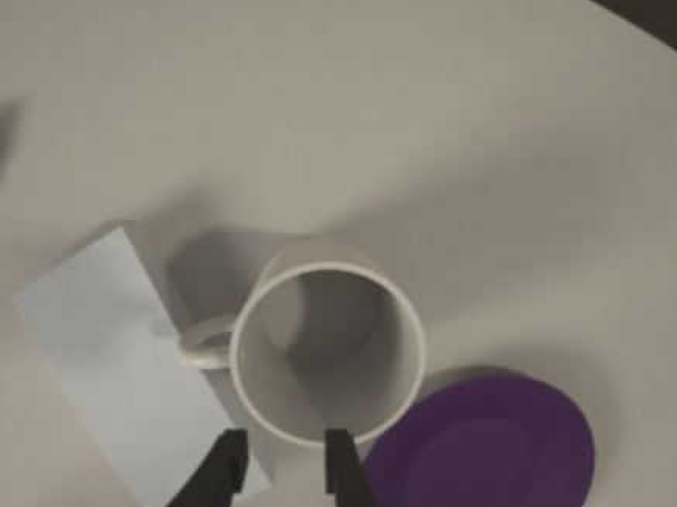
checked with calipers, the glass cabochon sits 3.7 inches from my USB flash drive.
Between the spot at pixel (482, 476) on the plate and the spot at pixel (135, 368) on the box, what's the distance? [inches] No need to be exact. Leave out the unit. 10
